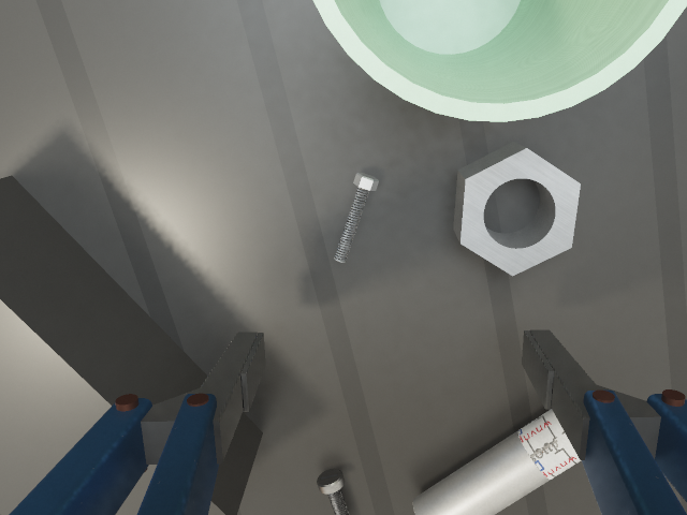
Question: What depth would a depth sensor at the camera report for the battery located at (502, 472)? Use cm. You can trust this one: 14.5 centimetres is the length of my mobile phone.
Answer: 19.1

